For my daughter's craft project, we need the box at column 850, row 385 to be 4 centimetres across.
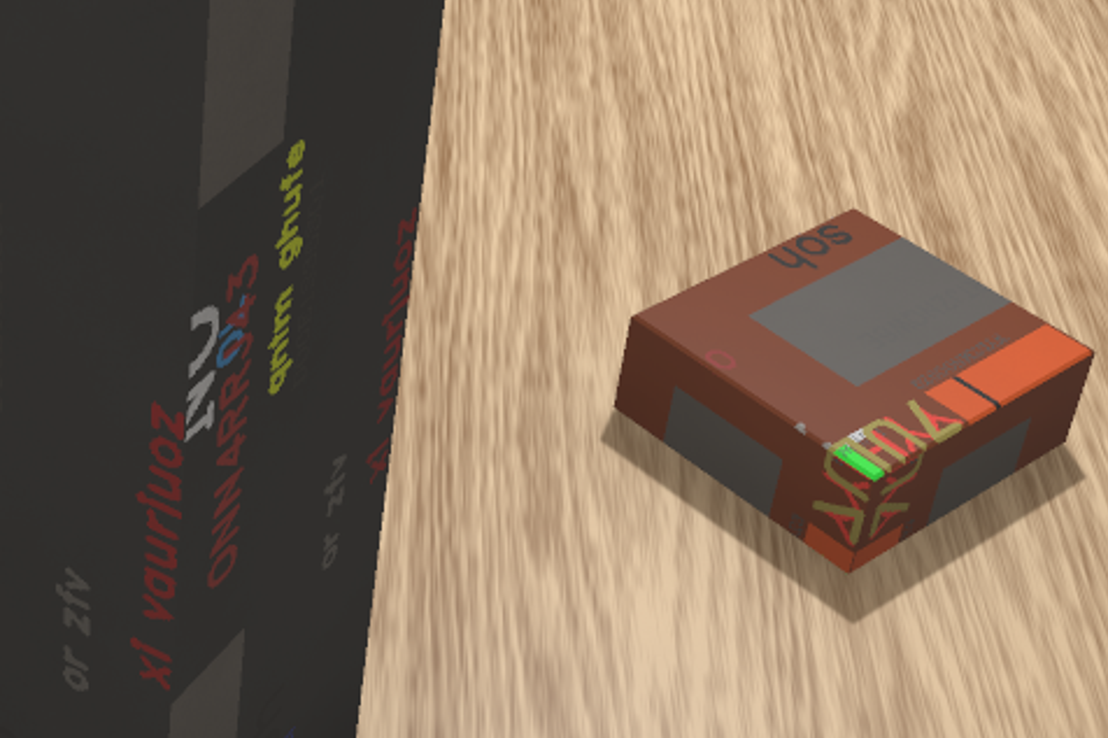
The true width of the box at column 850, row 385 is 8 centimetres.
